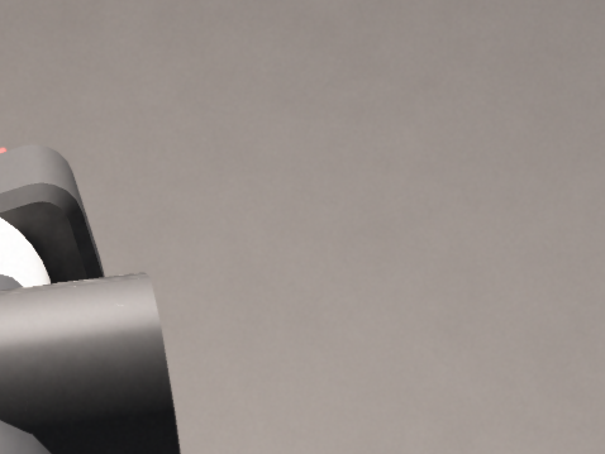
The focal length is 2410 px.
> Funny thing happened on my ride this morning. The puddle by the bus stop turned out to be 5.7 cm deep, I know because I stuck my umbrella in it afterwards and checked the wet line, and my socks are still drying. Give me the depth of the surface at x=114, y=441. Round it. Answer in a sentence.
Relative to the camera, the surface at x=114, y=441 sits at a depth of 48 cm.
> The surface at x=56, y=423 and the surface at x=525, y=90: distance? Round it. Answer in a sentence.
The segment joining the surface at x=56, y=423 and the surface at x=525, y=90 has a length of 175 cm.
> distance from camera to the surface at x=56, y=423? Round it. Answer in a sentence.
The distance between the lens and the surface at x=56, y=423 is 48 cm.
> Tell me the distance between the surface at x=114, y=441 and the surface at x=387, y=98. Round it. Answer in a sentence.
The distance from the surface at x=114, y=441 to the surface at x=387, y=98 is 173 cm.
